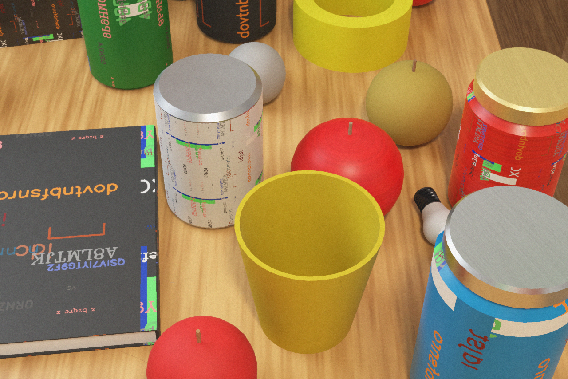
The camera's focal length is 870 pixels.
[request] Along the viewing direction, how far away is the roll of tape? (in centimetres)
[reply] approx. 75 cm
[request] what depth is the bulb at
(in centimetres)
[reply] approx. 63 cm
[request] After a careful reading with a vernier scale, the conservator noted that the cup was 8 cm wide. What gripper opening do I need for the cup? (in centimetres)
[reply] 8 cm
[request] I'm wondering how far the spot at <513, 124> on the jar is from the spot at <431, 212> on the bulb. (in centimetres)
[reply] approx. 9 cm
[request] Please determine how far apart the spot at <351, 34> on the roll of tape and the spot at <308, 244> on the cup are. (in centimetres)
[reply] approx. 23 cm
